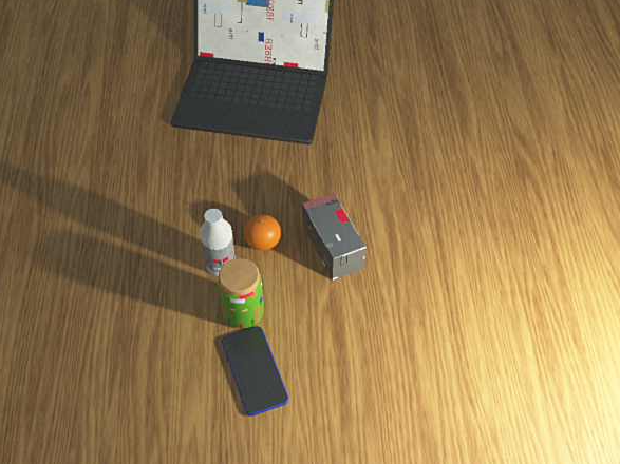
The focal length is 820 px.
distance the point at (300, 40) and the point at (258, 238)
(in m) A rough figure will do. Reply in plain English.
They're about 0.5 m apart.
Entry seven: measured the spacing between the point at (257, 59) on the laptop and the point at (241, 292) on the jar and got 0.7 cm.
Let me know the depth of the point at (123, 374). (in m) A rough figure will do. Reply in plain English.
Depth: 1.4 m.
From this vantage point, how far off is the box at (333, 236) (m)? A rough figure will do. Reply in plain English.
I'd estimate 1.5 m.
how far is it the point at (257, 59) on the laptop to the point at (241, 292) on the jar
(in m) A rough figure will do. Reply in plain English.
Roughly 0.7 m. The 0.7 cm figure must have the wrong number or unit.
